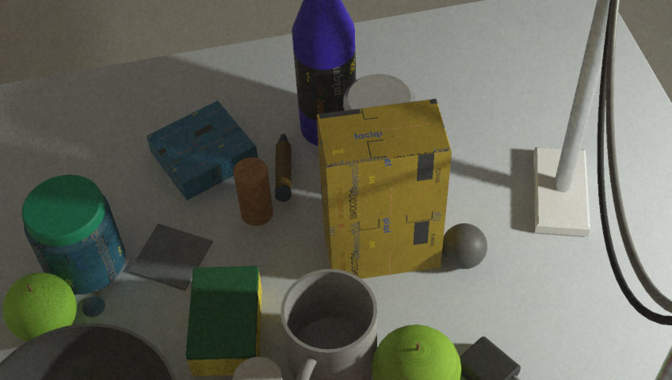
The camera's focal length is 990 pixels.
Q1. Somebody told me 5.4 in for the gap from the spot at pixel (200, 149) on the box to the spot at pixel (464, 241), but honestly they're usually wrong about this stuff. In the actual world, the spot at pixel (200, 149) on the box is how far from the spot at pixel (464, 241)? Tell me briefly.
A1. Straight line: 11.2 in.

